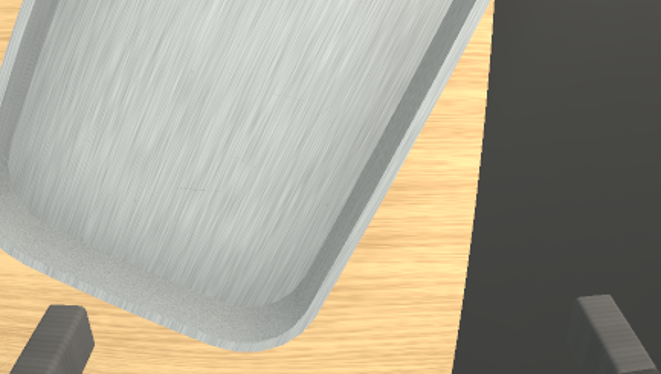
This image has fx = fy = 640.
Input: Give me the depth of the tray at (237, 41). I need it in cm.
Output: 25.3
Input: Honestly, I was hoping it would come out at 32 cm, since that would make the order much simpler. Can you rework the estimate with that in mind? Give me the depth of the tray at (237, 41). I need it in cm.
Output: 25.3
